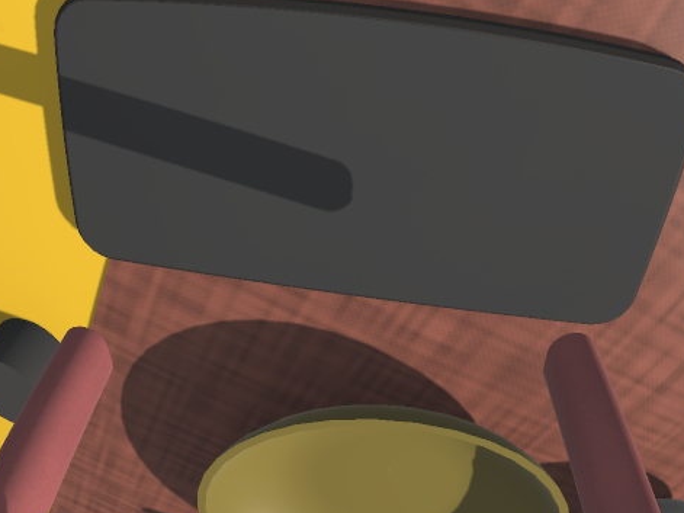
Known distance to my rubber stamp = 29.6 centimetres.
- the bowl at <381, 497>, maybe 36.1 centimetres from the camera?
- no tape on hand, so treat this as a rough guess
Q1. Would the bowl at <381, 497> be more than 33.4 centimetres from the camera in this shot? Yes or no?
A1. no

